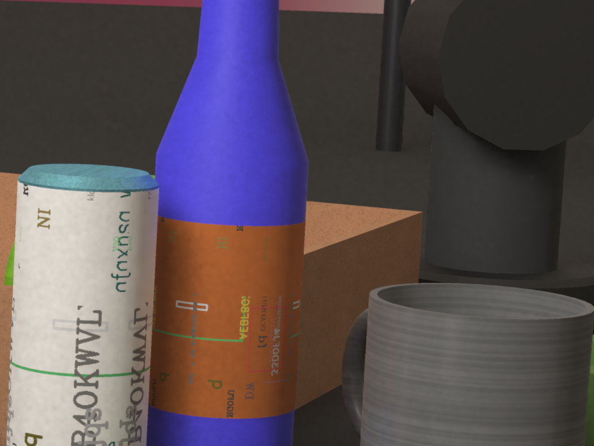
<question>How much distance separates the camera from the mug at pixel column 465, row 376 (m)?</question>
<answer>~0.928 m</answer>
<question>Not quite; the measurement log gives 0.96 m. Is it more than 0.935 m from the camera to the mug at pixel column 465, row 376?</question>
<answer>Yes</answer>
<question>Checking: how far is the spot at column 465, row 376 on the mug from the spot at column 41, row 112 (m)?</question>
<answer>~1.976 m</answer>
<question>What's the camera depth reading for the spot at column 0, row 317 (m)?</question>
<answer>~1.058 m</answer>
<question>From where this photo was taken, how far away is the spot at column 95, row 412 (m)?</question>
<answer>~0.95 m</answer>
